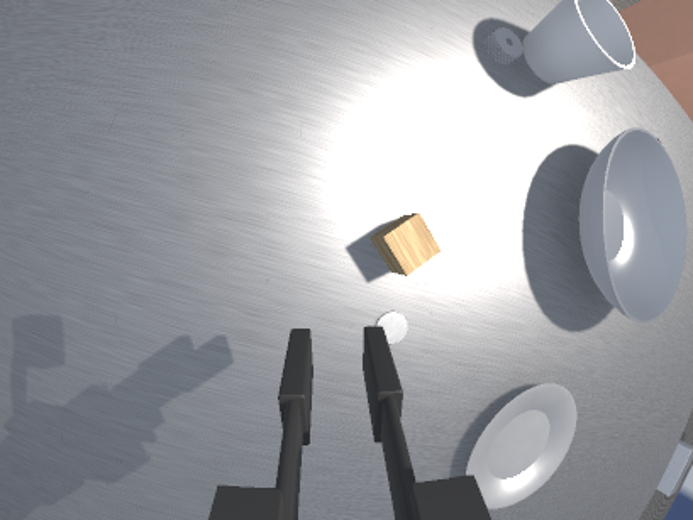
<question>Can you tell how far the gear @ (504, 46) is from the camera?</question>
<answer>The depth is 26.1 centimetres.</answer>
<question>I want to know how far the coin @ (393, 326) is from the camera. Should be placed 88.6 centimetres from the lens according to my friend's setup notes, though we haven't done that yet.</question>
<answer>Looks like 26.4 centimetres.</answer>
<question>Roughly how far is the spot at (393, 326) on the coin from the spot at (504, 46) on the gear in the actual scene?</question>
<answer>I'd say 26.7 centimetres.</answer>
